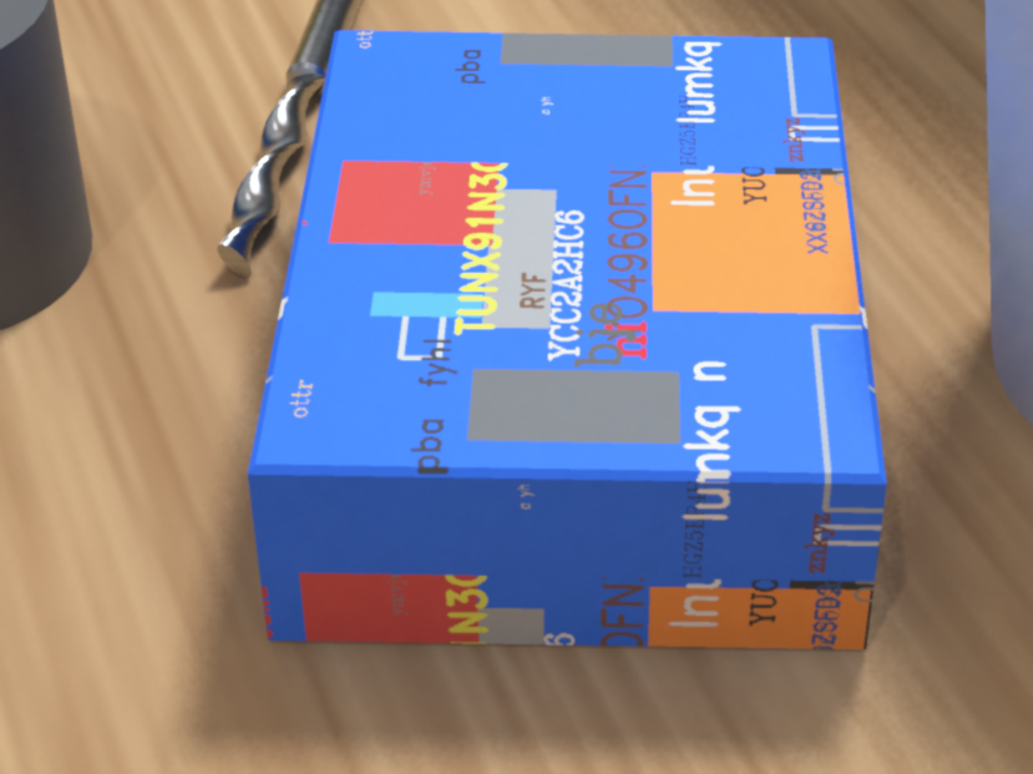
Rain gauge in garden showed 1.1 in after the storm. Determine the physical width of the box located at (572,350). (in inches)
2.7 in

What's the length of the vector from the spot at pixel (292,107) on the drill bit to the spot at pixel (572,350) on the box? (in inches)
3.7 in

